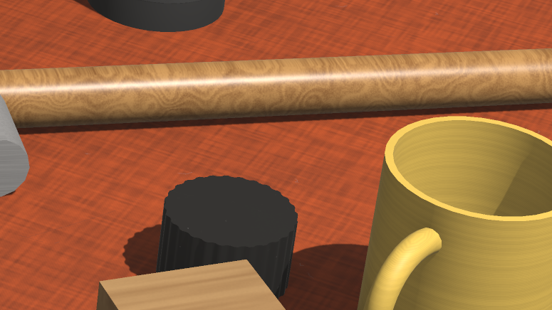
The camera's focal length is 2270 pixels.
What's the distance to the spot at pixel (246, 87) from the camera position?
968 mm.
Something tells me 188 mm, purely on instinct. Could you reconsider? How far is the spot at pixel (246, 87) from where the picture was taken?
968 mm.
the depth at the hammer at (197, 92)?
960 mm.
